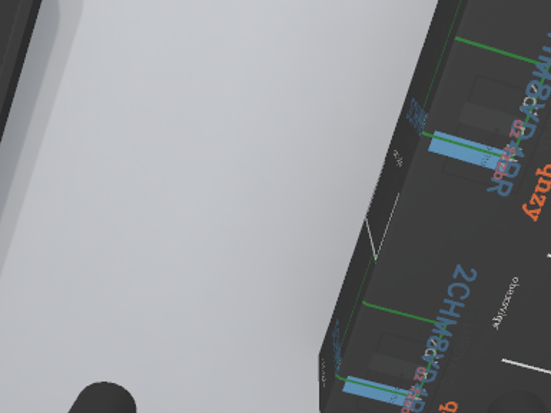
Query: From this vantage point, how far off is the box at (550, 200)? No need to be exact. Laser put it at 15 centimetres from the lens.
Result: Depth: 15 centimetres.
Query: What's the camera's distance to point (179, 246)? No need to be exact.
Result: That's 20 centimetres.
